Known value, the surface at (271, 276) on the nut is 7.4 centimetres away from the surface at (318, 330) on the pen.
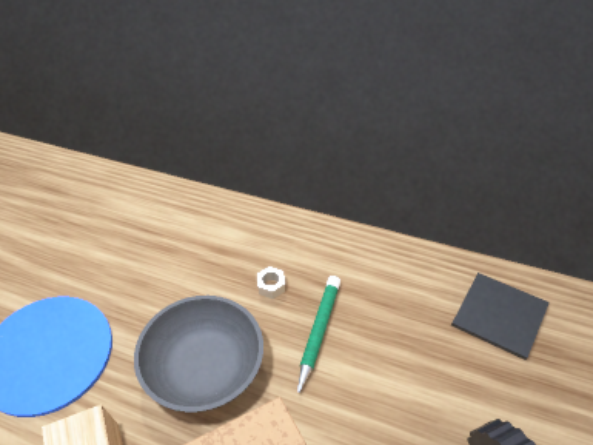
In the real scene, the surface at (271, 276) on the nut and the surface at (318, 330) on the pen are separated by 7.4 centimetres, point to point.
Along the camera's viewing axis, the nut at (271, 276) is 45 centimetres out.
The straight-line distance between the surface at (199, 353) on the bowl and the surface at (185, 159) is 71.8 centimetres.
